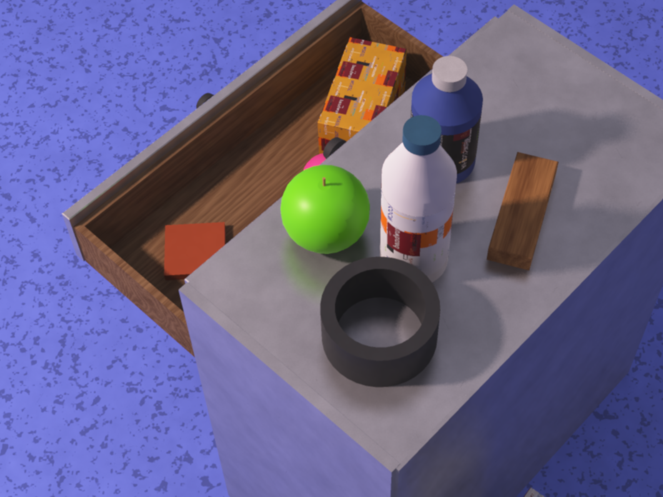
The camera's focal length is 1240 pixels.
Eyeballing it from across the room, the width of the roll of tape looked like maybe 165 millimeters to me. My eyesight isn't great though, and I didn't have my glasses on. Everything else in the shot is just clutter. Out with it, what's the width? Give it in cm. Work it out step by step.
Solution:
Depth ≈ 102.7 cm
Edge pixels: (321, 325), (438, 318)
Apparent size = √((438 − 321)² + (325 − 318)²) = 117 px
True size = depth × apparent size / focal length = 102.7 × 117 / 1240 = 9.7 cm
